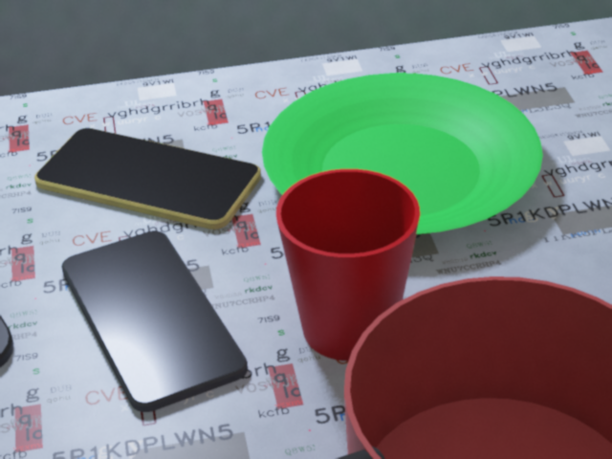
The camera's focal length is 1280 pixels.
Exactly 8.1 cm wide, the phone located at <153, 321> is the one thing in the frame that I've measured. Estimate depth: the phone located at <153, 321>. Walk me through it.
Physical size = 8.1 cm (from the question)
Edges: (101, 345), (202, 292)
Apparent size = sqrt((202 - 101)**2 + (345 - 292)**2) = 114 px
Distance = focal length * physical size / apparent size = 1280 * 8.1 / 114 = 90.9 cm
